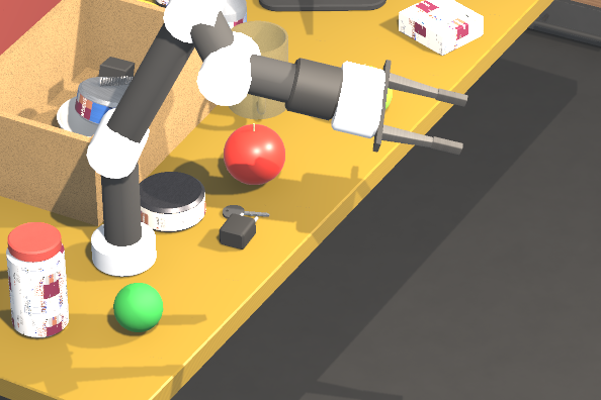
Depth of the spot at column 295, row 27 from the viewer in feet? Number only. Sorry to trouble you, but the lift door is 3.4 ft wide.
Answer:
12.8
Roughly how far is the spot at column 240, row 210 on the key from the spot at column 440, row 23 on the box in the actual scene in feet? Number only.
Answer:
1.5
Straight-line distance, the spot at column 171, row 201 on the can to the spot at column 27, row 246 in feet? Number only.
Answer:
0.9
